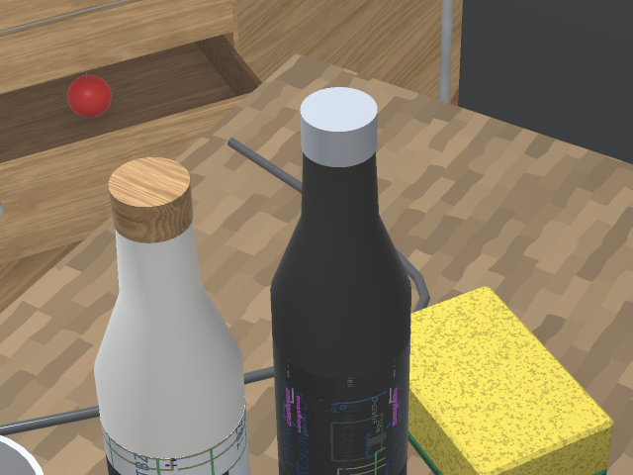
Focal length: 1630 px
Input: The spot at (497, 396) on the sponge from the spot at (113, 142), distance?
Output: Approximately 1375 mm.
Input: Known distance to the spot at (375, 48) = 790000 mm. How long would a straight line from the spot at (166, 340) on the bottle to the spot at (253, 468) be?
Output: Approximately 192 mm.
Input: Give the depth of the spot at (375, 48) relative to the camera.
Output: 790000 mm can't be right. It looks like about 2746 mm.
